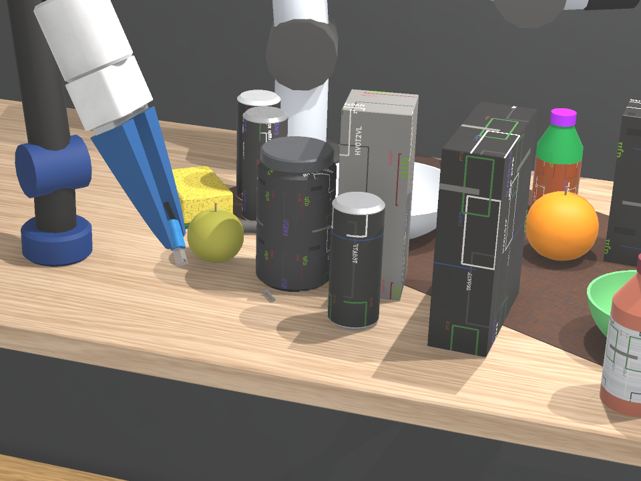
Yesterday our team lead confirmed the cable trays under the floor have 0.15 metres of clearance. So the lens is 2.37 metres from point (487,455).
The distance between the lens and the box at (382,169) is 1.39 metres.
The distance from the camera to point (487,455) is 2.37 metres.
